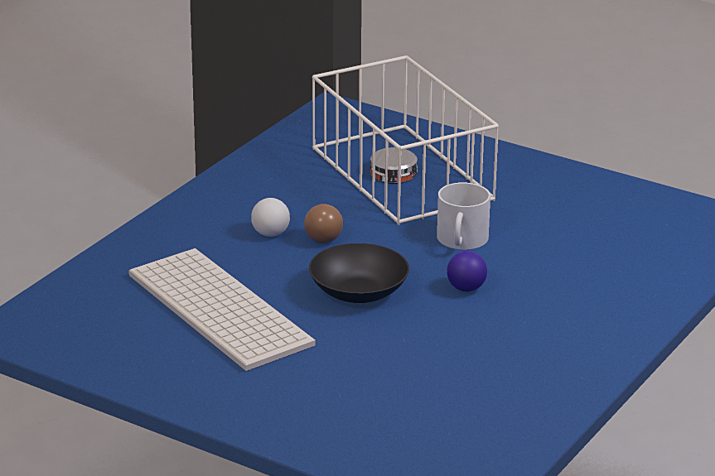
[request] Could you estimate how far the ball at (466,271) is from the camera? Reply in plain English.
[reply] 11.3 ft from the camera.
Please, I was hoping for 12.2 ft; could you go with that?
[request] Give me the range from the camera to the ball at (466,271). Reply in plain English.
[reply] Roughly 11.3 ft from the viewpoint.
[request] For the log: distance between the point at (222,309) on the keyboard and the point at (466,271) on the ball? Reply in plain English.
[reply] Estimated: 1.3 ft.
